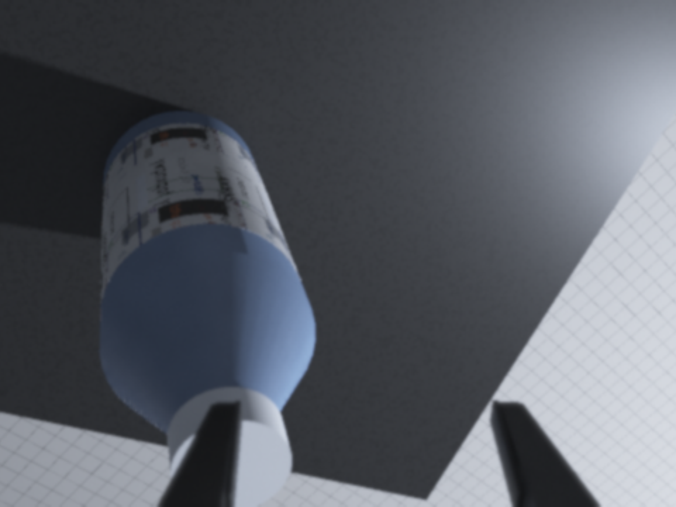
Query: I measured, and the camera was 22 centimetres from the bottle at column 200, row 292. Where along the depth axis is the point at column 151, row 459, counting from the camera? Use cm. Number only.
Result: 41.3
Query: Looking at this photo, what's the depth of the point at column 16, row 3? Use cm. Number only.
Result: 29.5
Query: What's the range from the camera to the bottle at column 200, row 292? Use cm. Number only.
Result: 22
